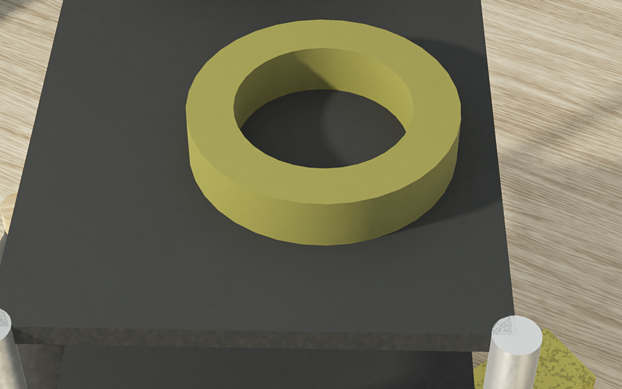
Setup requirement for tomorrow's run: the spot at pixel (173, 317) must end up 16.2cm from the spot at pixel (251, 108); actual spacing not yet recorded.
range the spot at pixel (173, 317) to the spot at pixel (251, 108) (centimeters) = 12
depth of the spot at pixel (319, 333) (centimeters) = 53
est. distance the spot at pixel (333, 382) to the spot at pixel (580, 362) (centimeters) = 52.1
